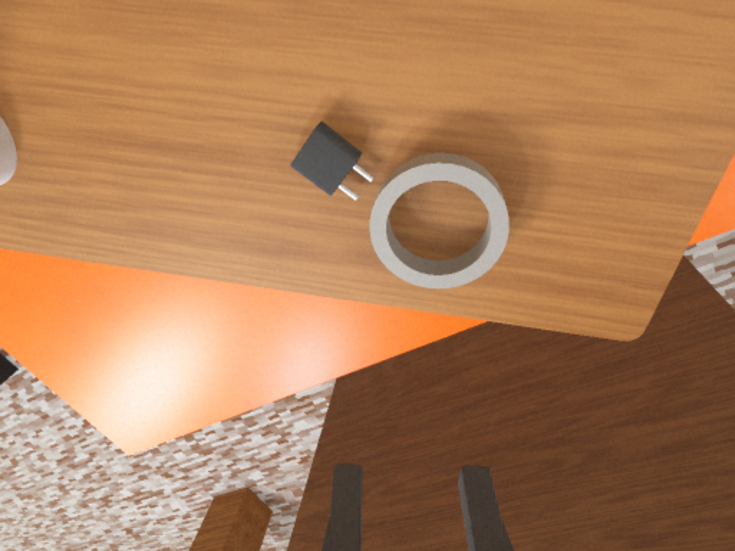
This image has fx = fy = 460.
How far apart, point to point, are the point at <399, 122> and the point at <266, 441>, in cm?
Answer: ~176.1 centimeters
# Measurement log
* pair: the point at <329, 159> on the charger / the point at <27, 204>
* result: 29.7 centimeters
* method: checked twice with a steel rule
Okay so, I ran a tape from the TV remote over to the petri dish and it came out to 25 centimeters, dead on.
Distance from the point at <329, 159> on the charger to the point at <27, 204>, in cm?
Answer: 29.7 centimeters
